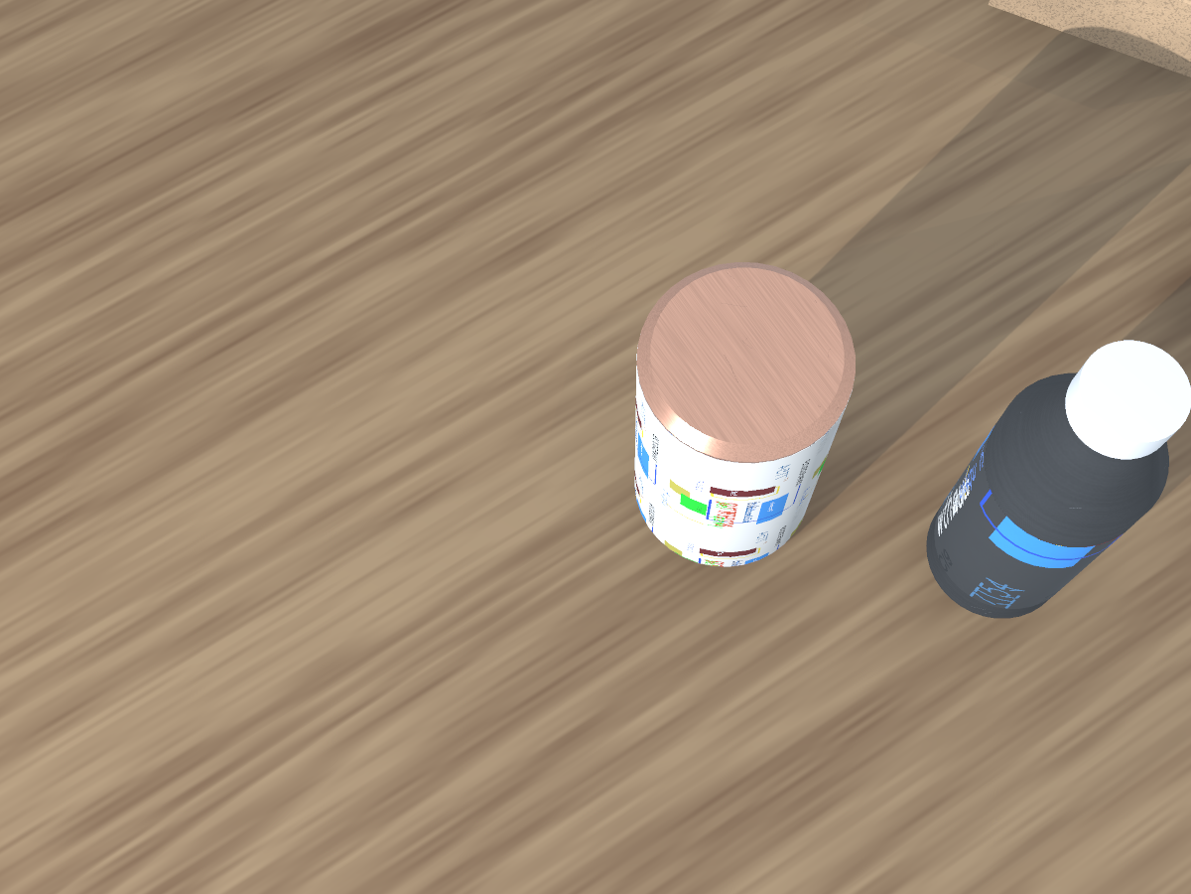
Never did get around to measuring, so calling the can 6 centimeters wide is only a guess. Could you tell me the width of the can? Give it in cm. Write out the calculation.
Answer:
Depth ≈ 42.7 cm
Endpoints: (635, 412), (842, 416)
Size in the image = √((842 - 635)² + (416 - 412)²) = 207 px
Focal length ≈ 1410 px
True size = depth · size in the image / focal length = 42.7 · 207 / 1410 = 6.3 cm
